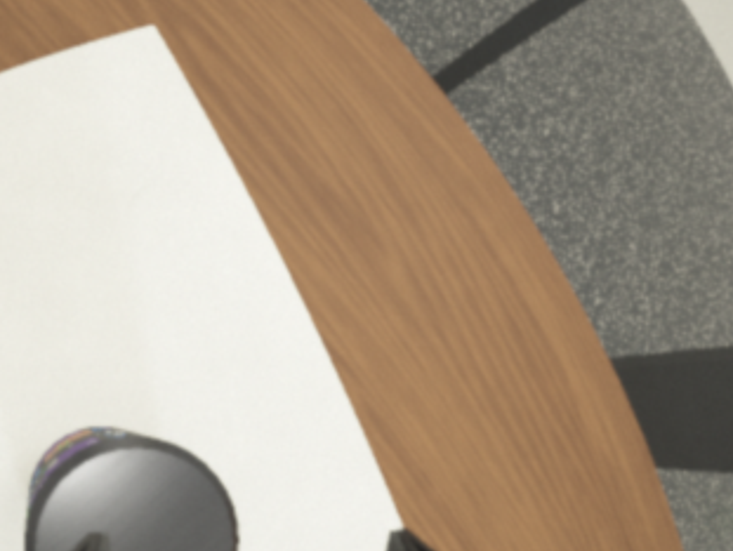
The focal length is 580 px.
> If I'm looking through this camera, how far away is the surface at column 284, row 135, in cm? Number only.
35
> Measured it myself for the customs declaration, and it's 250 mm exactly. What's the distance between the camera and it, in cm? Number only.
25
